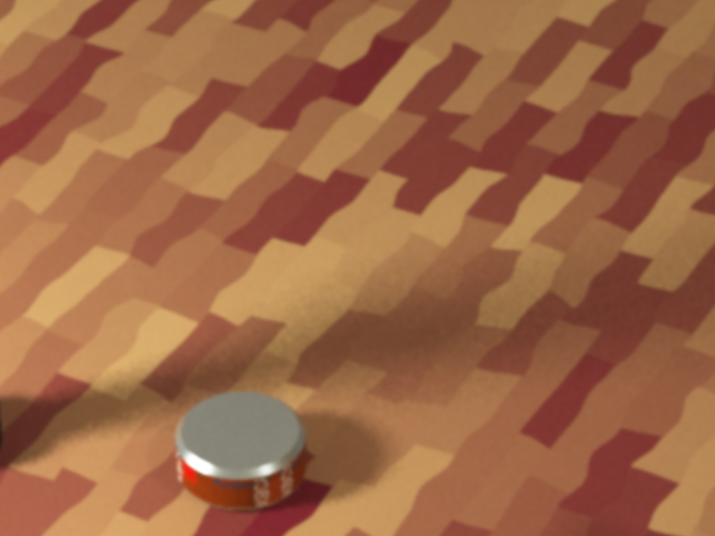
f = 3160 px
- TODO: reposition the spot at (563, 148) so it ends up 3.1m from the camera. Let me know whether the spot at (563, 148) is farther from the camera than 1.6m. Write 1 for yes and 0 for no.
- 1
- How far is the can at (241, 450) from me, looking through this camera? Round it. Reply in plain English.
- The depth at the can at (241, 450) is 2m.
